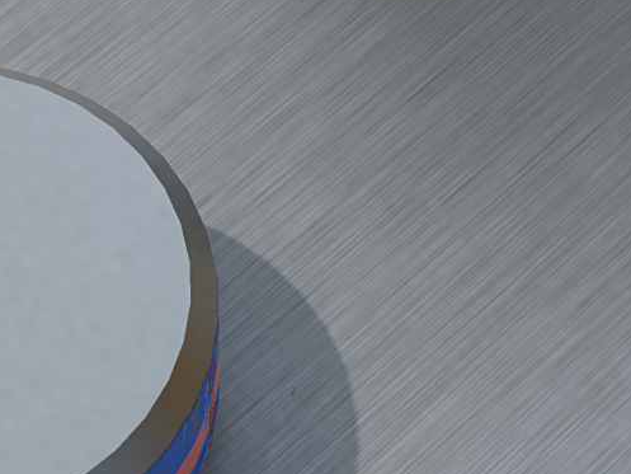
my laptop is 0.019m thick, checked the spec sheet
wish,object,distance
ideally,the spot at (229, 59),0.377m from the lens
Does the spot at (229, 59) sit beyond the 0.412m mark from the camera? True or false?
true
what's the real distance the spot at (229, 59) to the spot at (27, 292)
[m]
roughly 0.08m
